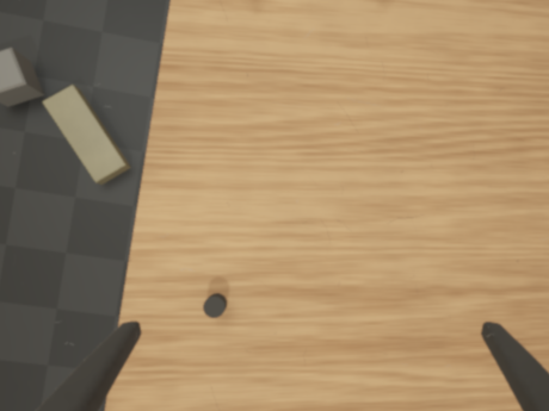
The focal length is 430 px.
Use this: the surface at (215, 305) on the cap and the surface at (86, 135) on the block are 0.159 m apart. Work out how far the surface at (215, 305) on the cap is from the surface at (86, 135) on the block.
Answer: 0.159 m.
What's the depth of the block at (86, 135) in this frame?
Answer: About 0.338 m.
